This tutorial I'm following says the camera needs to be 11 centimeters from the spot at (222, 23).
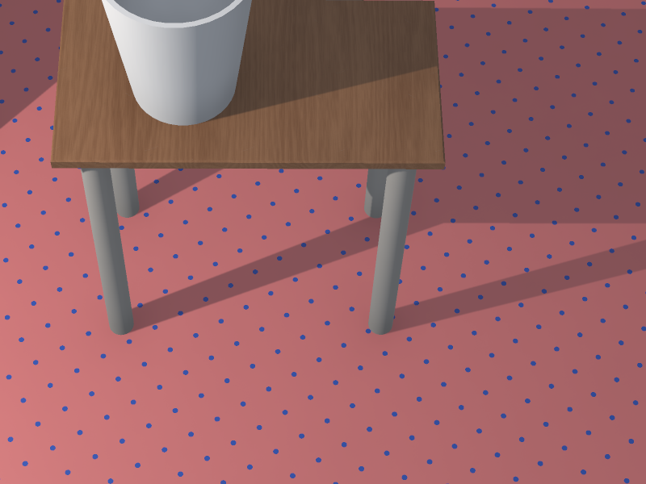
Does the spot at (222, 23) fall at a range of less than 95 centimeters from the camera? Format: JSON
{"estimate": true}
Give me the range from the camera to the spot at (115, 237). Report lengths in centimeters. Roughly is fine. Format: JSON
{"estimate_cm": 95}
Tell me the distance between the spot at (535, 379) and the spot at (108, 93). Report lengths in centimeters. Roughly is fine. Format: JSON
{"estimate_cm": 35}
